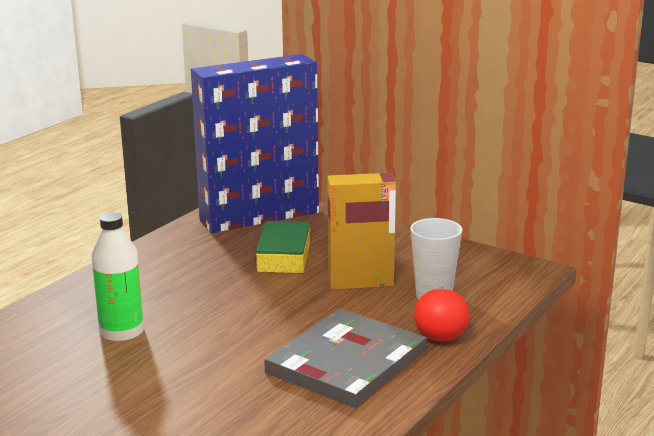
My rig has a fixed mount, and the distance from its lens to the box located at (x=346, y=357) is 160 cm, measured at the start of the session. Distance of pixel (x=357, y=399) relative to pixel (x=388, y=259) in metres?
0.37 meters

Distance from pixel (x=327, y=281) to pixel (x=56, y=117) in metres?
3.55 meters

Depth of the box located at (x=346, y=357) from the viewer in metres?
1.6 meters

